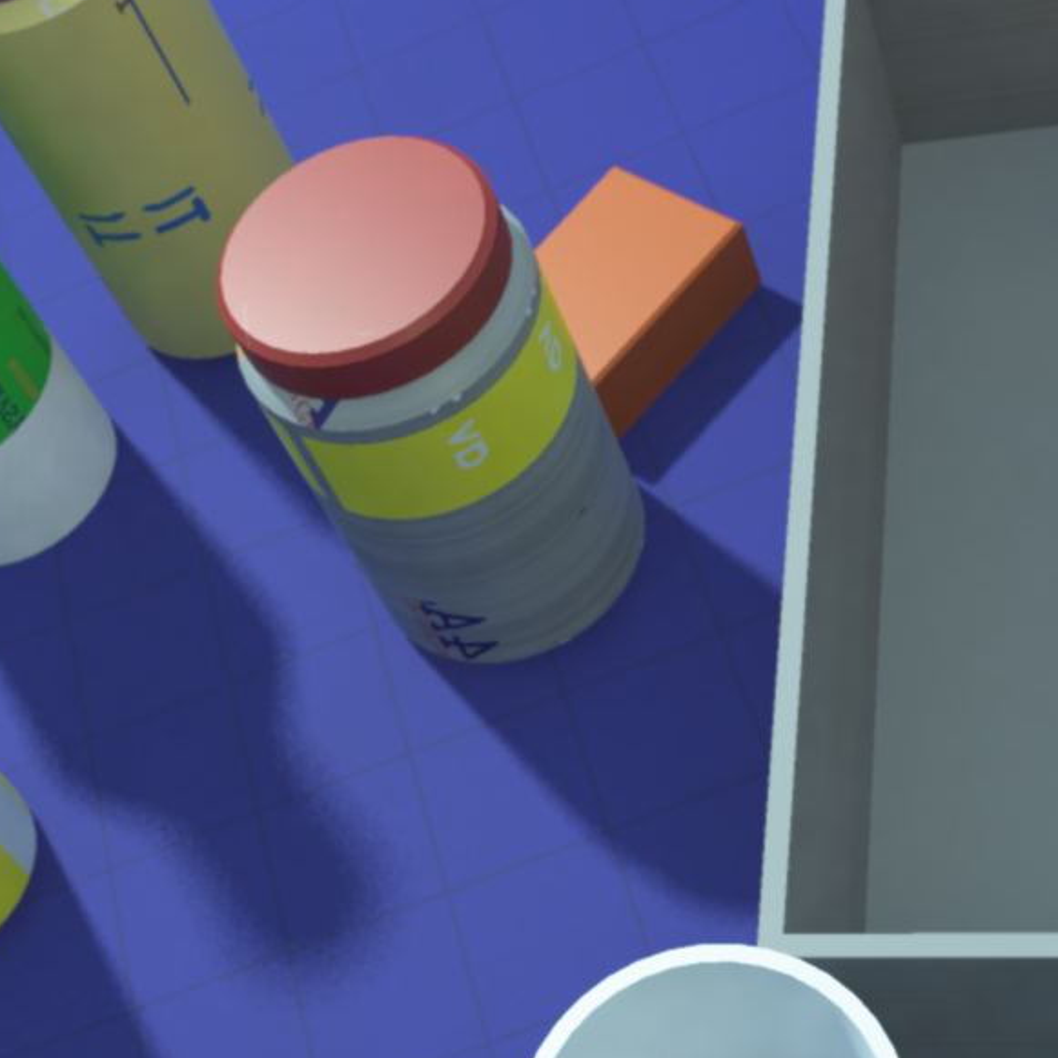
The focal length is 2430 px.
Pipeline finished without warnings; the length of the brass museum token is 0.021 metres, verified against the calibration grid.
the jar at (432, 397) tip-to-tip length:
0.126 metres
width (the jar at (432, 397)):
0.064 metres
